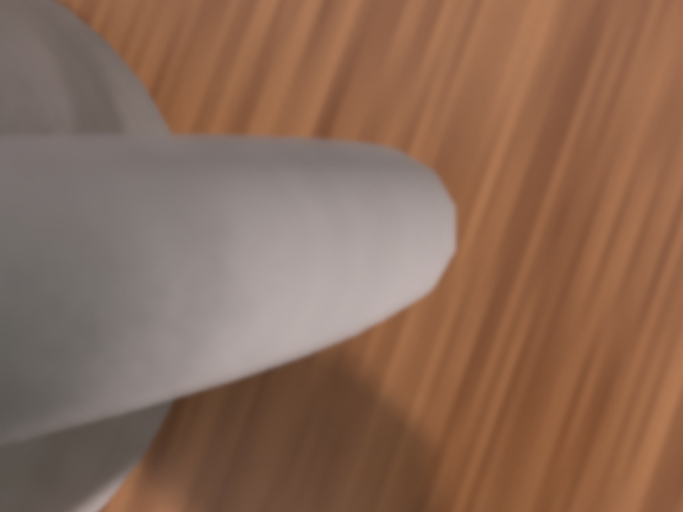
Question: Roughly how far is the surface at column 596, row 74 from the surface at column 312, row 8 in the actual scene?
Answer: About 3.5 centimeters.

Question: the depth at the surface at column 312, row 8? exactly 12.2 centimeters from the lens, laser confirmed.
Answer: Based on your figure, 12.2 centimeters.

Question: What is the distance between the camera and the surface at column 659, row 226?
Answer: That's 11.5 centimeters.

